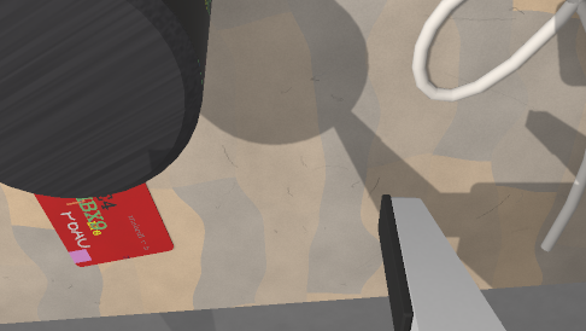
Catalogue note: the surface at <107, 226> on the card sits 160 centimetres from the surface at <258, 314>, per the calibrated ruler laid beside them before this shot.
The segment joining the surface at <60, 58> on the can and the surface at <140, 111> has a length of 2.8 centimetres.
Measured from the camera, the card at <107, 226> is 41.8 centimetres away.
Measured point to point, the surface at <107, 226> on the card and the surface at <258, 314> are 160 centimetres apart.
